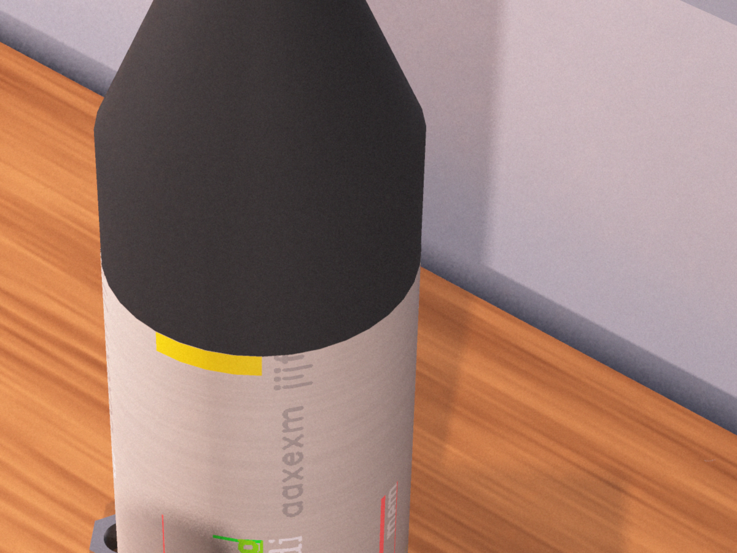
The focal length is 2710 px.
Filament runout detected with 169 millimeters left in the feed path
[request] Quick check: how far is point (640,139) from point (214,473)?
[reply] 240 millimeters
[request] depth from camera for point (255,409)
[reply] 626 millimeters
